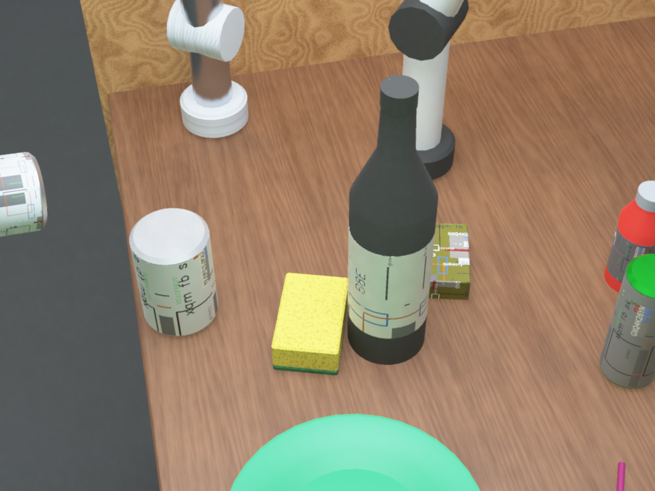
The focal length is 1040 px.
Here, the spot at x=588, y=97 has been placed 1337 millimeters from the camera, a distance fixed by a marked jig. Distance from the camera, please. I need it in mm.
1337 millimeters.

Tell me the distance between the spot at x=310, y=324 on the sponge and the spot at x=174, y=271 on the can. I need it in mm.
145 millimeters.

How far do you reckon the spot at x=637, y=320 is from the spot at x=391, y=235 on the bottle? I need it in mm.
242 millimeters.

